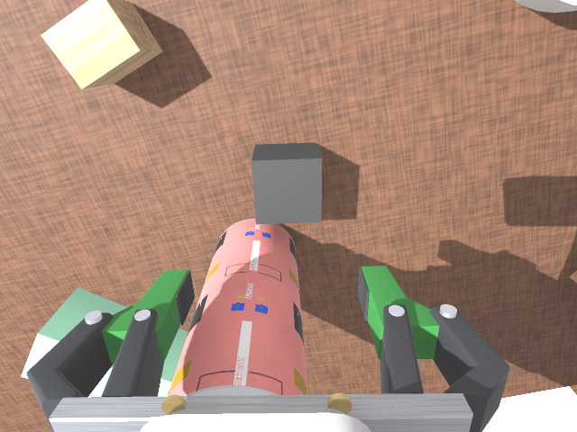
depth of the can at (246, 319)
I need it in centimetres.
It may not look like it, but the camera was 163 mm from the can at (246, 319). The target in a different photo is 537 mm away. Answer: 16.3 centimeters.
